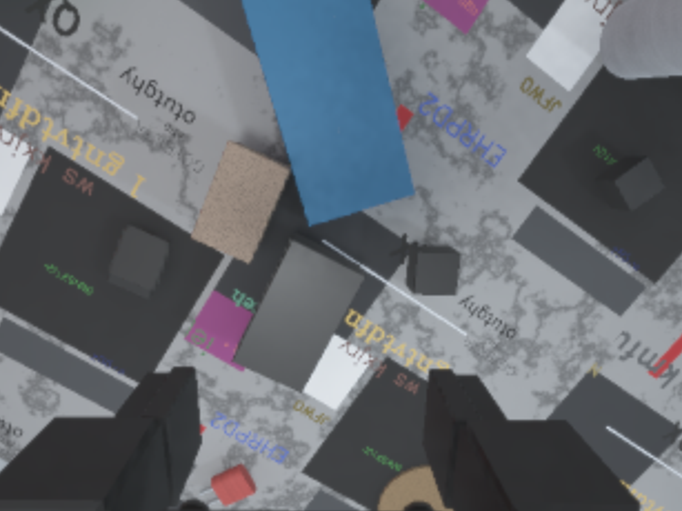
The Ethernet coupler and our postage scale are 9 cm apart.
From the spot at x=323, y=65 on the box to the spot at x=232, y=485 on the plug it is 34 cm.
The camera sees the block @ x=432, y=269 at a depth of 37 cm.
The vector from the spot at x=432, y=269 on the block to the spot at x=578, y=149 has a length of 14 cm.
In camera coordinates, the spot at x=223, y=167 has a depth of 32 cm.
